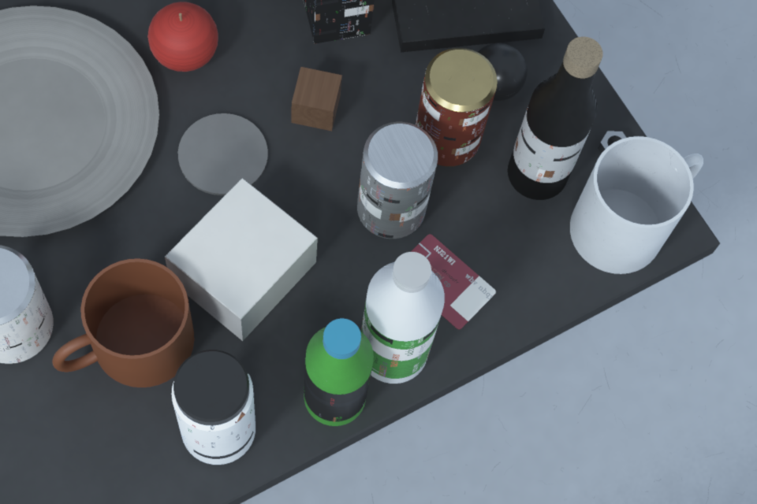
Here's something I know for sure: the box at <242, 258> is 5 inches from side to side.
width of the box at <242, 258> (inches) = 5
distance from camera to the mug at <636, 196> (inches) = 59
